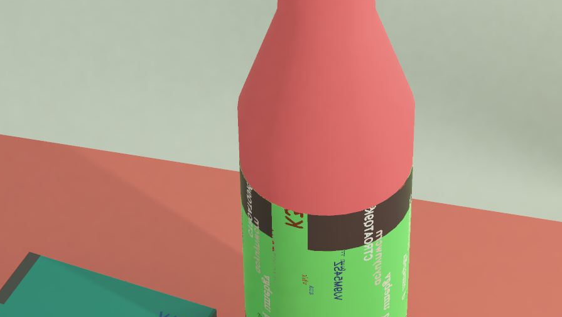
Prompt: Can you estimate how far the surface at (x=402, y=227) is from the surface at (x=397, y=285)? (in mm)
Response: About 27 millimetres

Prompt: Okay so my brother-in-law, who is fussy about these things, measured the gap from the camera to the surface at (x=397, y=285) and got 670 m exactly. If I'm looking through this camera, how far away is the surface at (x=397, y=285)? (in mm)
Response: That 670 m doesn't fit this picture. I'd estimate 670 millimetres.

